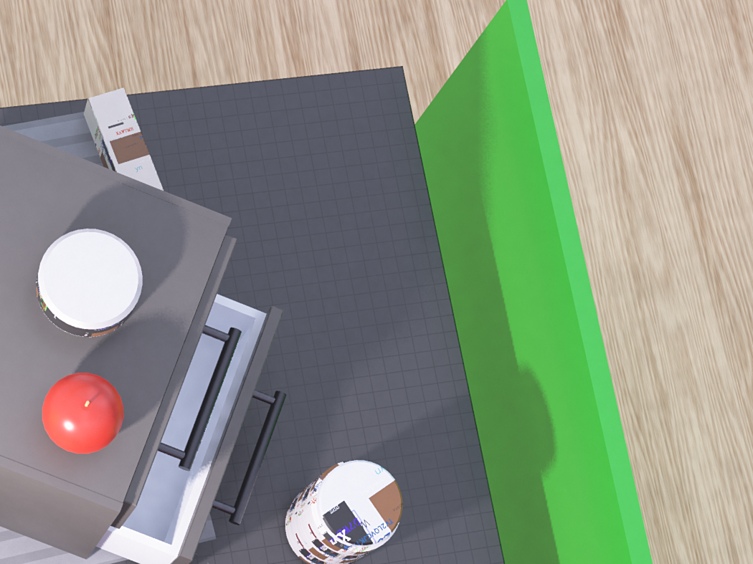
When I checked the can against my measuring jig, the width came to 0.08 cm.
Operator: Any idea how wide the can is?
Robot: About 0.08 m, going by the photo. Is 0.08 cm a typo?
